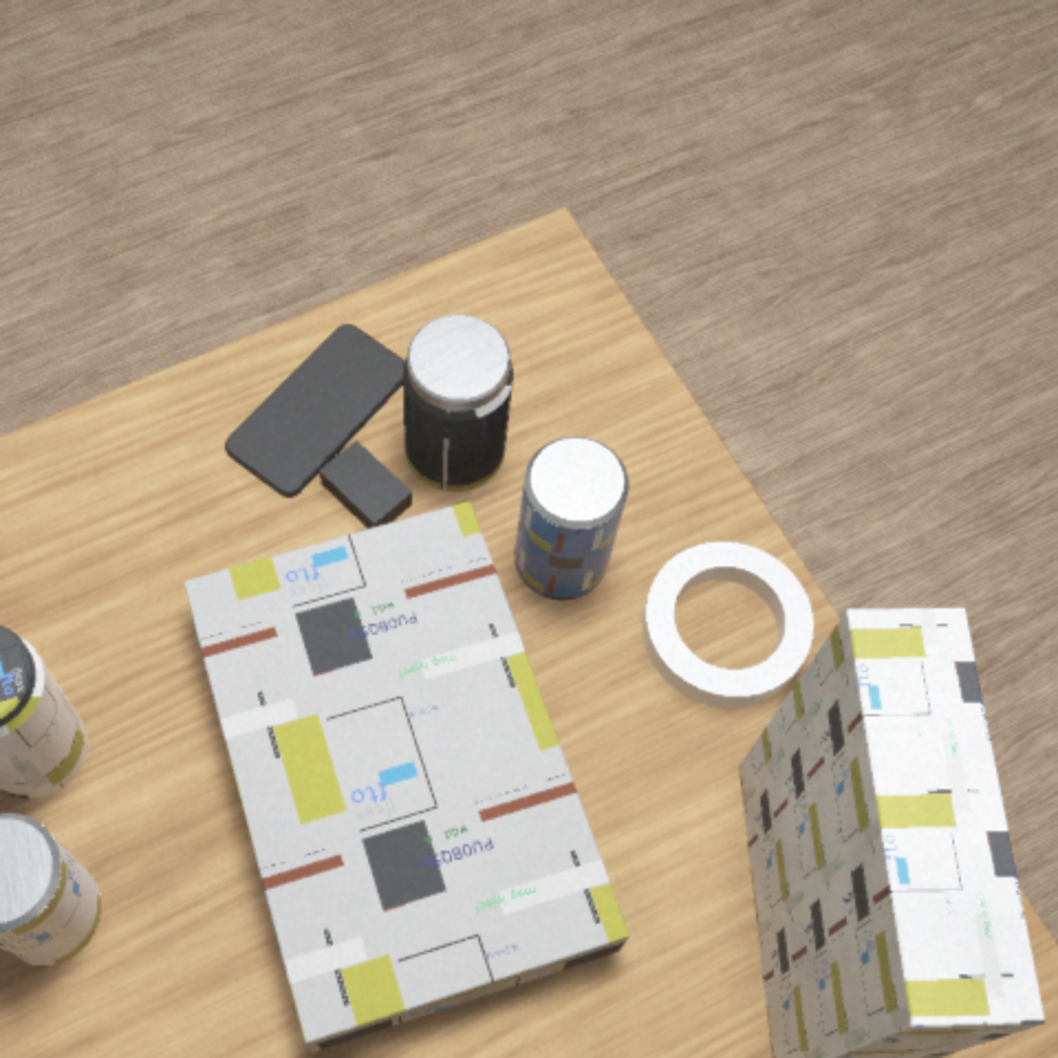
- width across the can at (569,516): 61 mm
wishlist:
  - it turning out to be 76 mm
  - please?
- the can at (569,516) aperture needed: 61 mm
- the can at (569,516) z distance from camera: 899 mm
